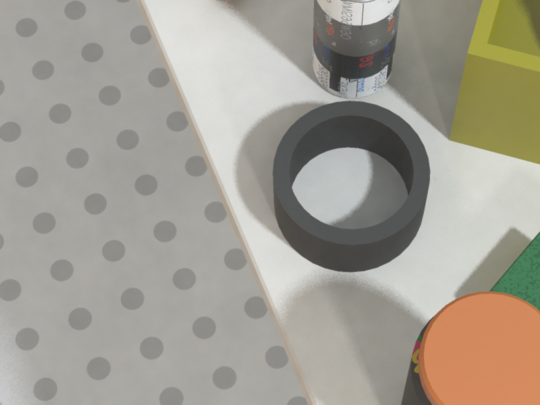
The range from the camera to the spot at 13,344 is 164.1 cm.
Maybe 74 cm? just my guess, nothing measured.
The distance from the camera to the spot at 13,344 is 164.1 cm.
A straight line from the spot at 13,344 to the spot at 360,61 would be 76.8 cm long.
